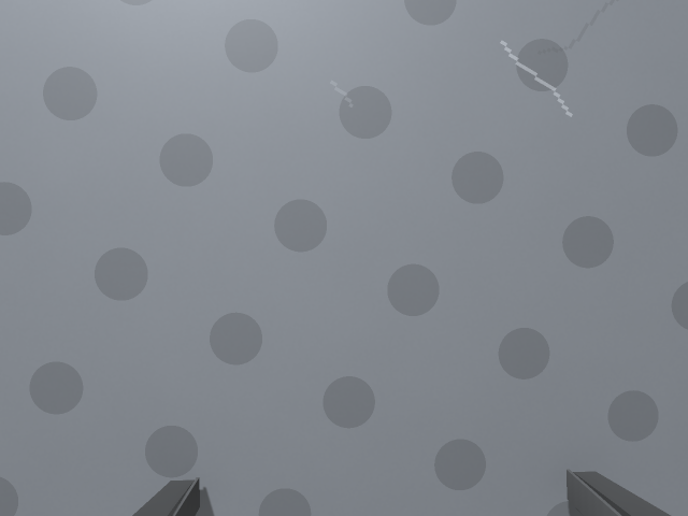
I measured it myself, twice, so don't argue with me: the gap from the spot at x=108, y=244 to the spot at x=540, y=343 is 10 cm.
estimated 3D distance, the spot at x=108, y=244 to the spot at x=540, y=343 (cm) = 10
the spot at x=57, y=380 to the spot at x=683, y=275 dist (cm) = 14
